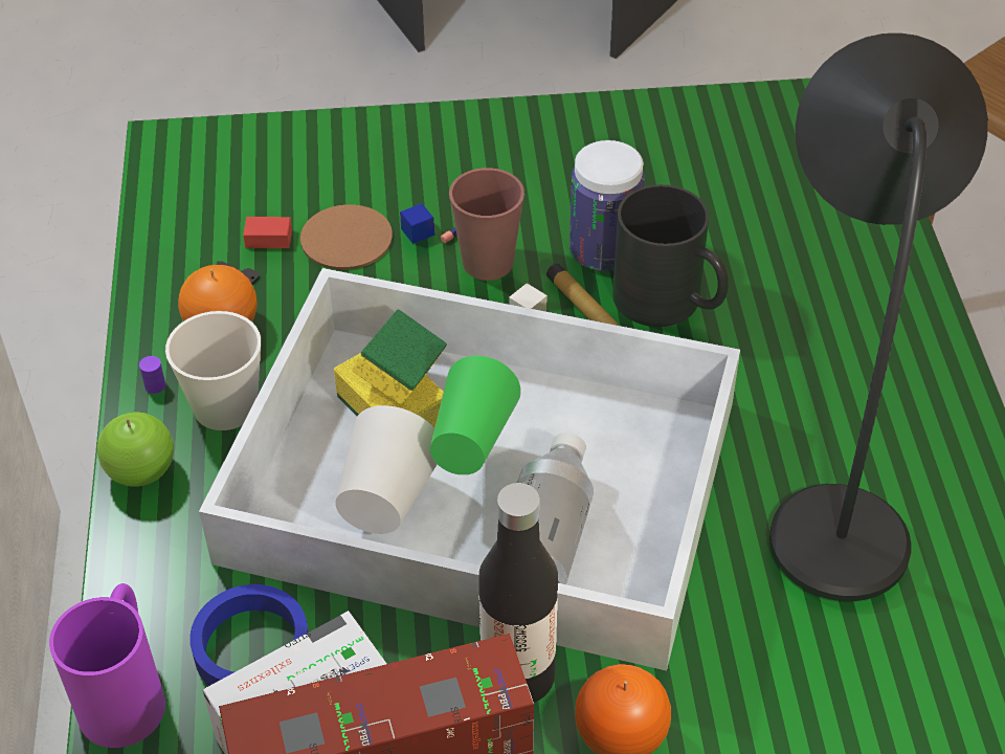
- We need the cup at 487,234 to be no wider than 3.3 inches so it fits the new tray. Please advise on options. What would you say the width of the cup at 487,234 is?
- 2.5 inches
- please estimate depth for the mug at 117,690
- 48.4 inches
